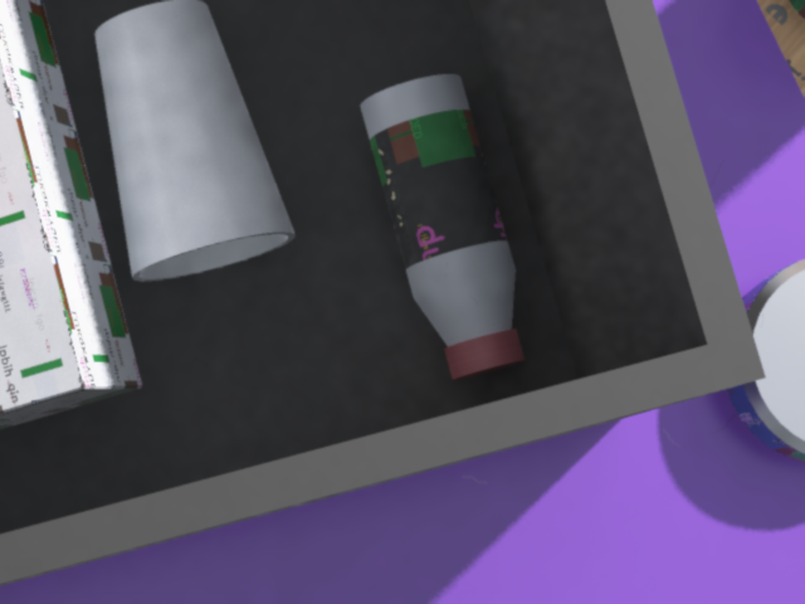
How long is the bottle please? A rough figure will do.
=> 12 centimeters.
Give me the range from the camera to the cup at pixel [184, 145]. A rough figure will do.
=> 70 centimeters.
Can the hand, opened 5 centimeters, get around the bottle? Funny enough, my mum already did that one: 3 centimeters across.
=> Yes.
